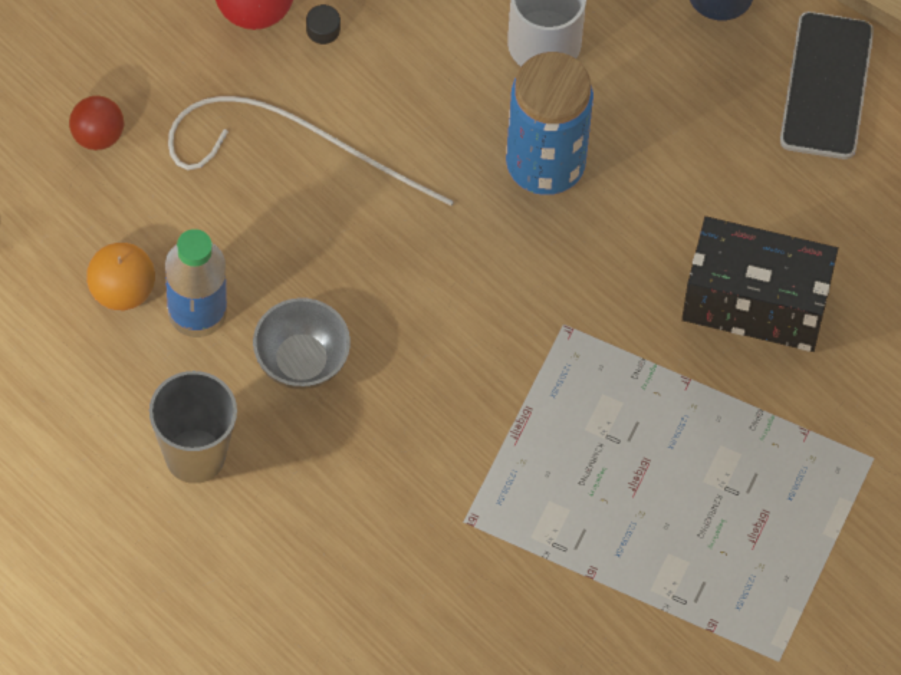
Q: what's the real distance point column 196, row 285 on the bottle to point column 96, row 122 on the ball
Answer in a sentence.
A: A straight line from point column 196, row 285 on the bottle to point column 96, row 122 on the ball would be 0.7 feet long.
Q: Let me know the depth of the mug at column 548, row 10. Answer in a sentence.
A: The z-distance from the camera to the mug at column 548, row 10 is 14.8 feet.
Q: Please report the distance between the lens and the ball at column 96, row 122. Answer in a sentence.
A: Seen from the camera, the ball at column 96, row 122 lies at a depth of 14.4 feet.
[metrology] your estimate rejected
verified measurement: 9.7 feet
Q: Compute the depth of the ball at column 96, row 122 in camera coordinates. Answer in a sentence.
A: The ball at column 96, row 122 has a depth from the camera of 9.7 feet.
